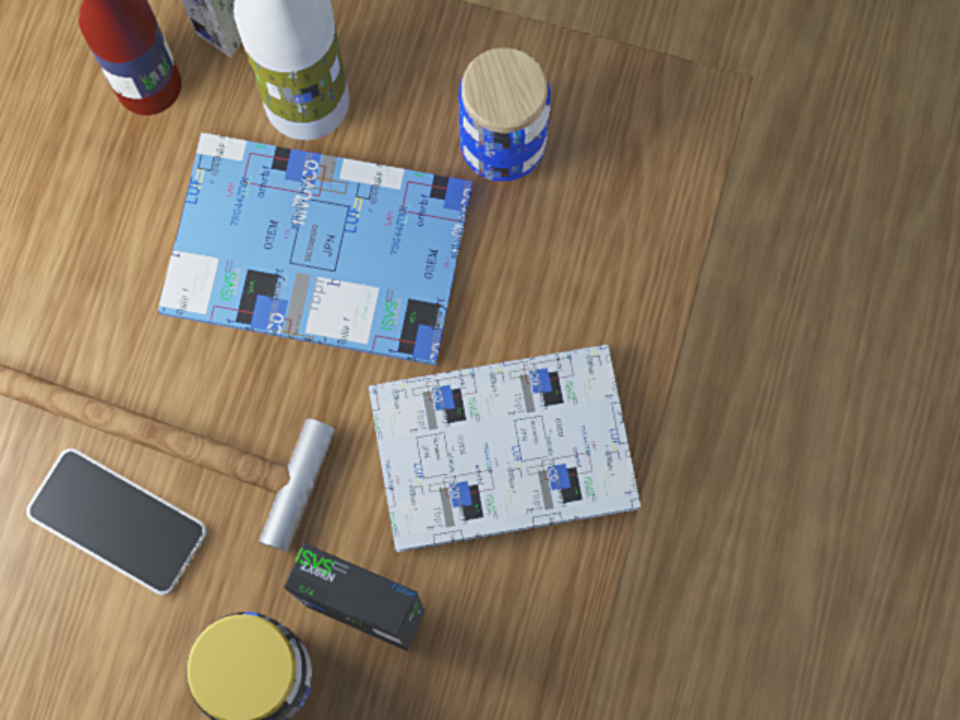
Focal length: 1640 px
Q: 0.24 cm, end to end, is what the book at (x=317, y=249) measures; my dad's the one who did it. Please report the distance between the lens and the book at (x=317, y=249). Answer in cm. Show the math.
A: 0.24 cm can't be right, so I'll go by the picture.
Actual size ≈ 24.3 cm
Edge pixels: (180, 223), (453, 273)
Apparent size = √((453 − 180)² + (273 − 223)²) = 278 px
Depth = focal length × actual size / apparent size = 1640 × 24.3 / 278 = 143.4 cm
